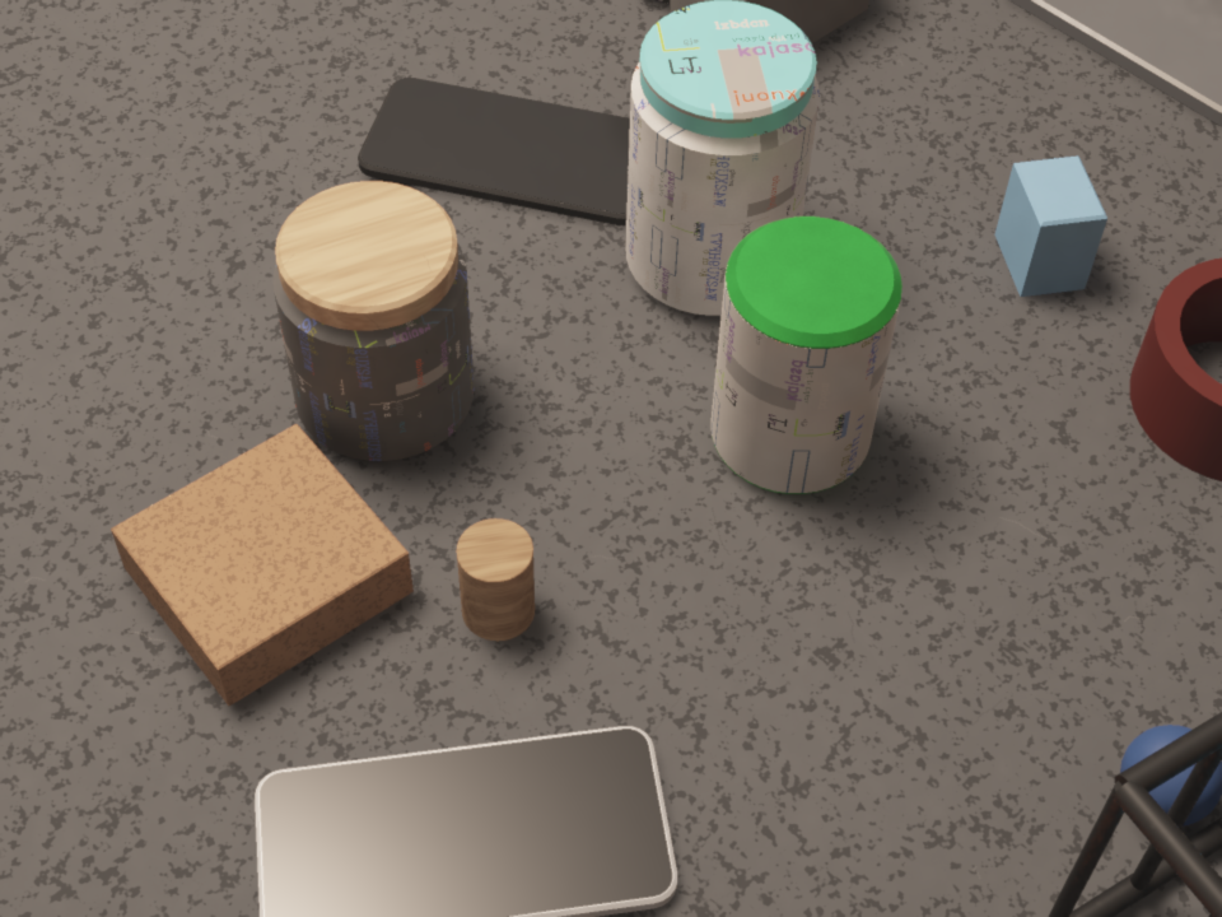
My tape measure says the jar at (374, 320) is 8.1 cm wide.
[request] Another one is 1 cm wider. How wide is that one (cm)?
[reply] 9.1 cm
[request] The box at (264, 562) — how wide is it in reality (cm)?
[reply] approx. 9.6 cm
